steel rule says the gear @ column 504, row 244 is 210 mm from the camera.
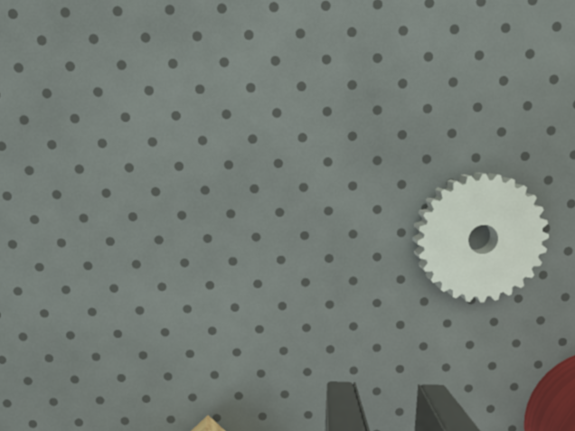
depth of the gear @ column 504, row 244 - 210 mm
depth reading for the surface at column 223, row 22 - 201 mm
